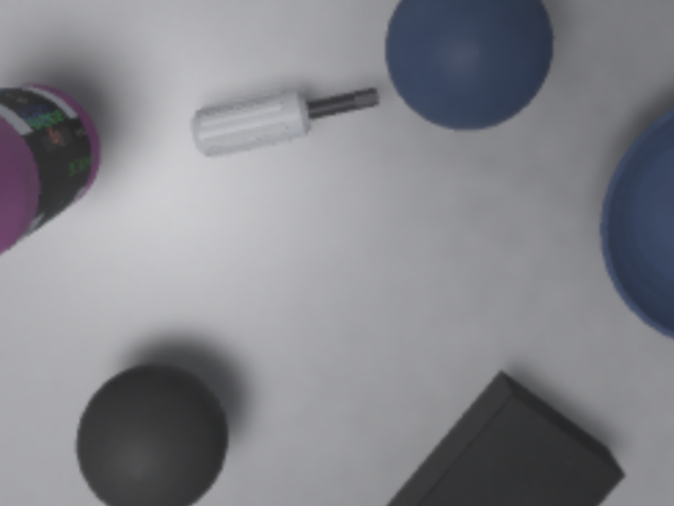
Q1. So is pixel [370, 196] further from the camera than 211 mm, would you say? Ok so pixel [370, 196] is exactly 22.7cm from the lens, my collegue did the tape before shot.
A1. yes

